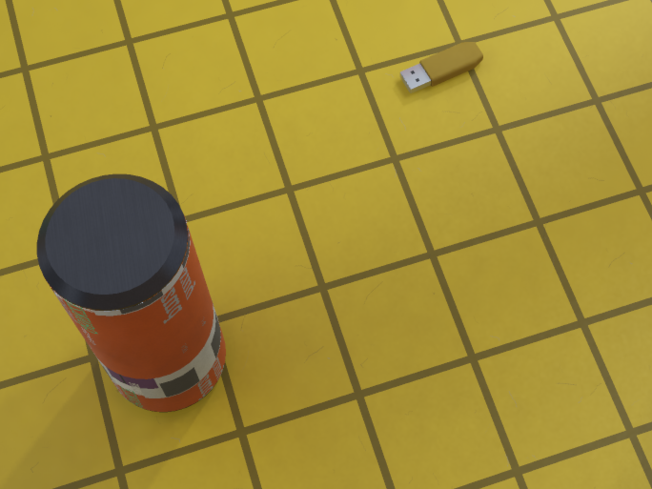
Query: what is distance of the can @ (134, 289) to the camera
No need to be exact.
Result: 38 cm.
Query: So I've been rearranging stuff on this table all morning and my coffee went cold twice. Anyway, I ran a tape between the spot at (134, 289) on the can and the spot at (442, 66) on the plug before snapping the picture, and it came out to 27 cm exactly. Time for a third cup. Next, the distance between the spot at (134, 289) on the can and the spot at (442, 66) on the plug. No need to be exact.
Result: 27 cm.
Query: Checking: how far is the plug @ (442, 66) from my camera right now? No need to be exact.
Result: 62 cm.
